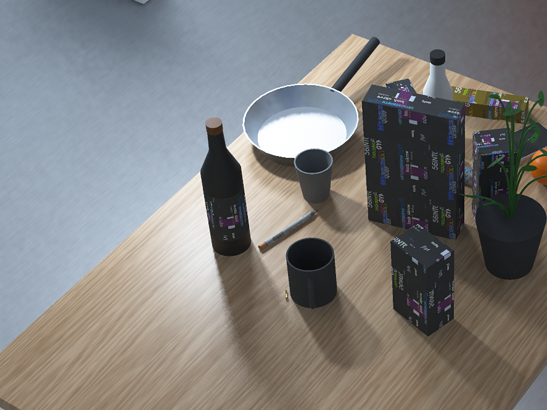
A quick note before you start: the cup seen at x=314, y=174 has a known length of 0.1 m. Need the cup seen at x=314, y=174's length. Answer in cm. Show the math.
Actual size ≈ 10.0 cm (given)
So the length is 10.0 cm.
